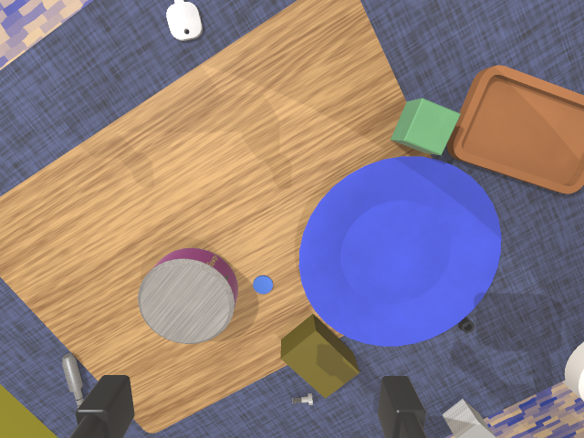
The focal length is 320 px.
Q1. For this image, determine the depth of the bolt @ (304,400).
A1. 34.5 centimetres.

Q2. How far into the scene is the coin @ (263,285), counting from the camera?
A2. 31.3 centimetres.

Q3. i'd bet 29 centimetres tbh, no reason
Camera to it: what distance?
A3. 31.3 centimetres.

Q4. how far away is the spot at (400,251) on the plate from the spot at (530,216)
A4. 13 centimetres.

